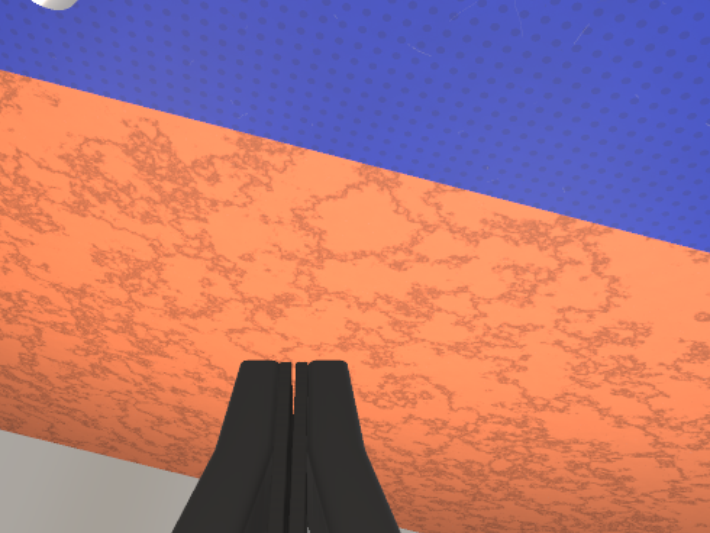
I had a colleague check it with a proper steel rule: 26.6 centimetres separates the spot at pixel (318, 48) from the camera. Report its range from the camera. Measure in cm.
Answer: 26.6 centimetres
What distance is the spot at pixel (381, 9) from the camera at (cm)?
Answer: 24.7 centimetres
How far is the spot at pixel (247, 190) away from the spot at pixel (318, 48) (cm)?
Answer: 103.5 centimetres
